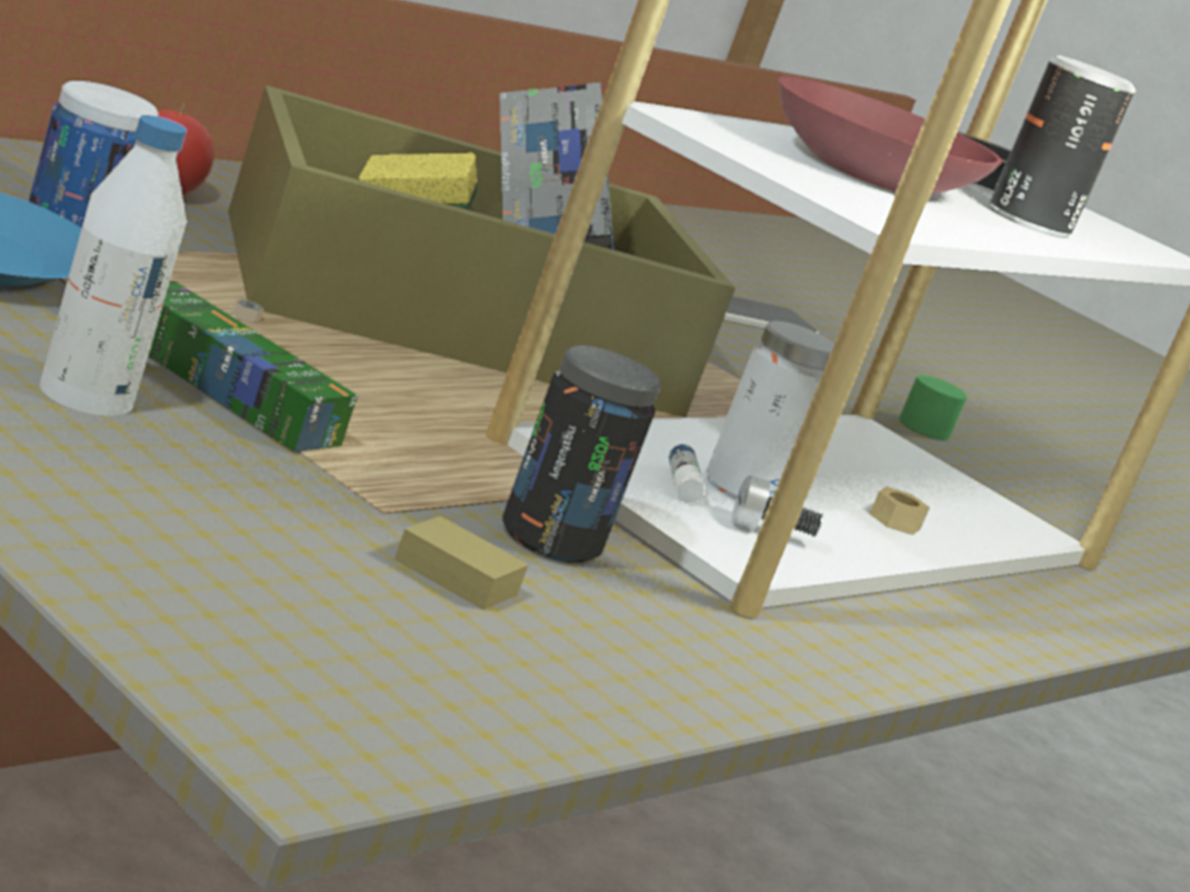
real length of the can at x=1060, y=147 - 0.12 meters
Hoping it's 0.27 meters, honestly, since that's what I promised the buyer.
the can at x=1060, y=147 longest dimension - 0.12 meters
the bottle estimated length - 0.2 meters
